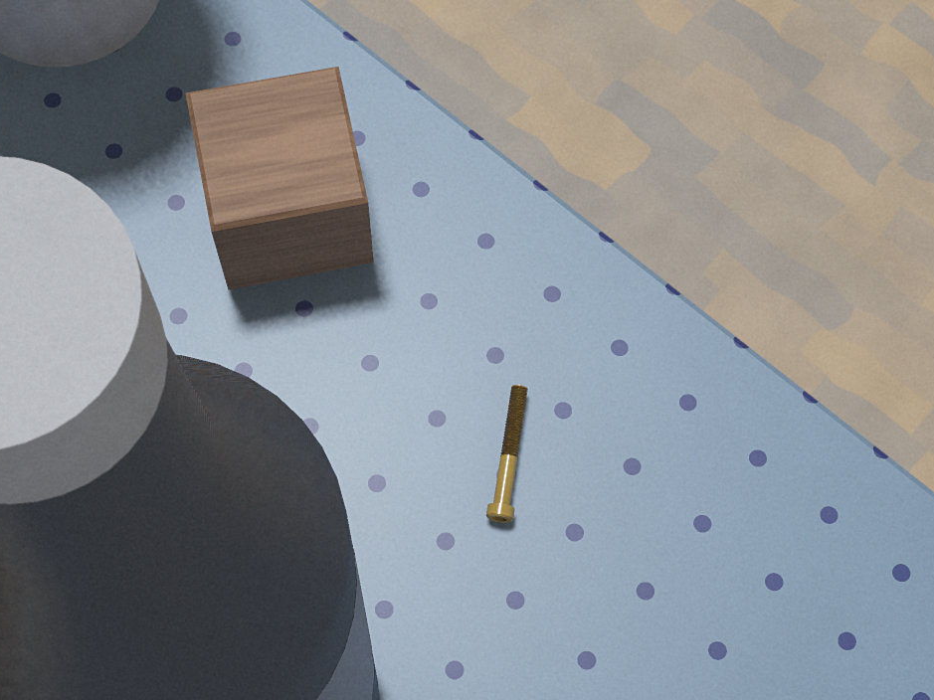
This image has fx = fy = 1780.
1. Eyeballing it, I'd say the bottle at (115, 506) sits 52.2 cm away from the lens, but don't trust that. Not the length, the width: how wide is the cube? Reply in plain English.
Something like 3.4 cm.
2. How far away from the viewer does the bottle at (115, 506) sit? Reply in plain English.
The bottle at (115, 506) sits about 19 cm away.
